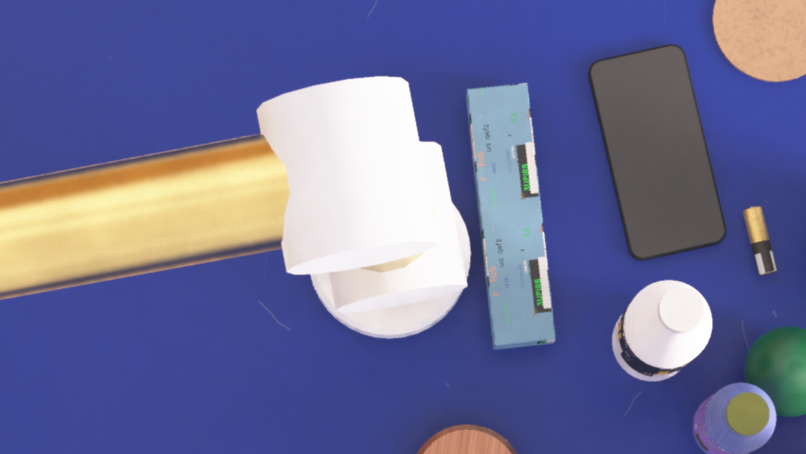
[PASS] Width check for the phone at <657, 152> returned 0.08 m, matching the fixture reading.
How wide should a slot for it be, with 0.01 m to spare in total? 0.09 m
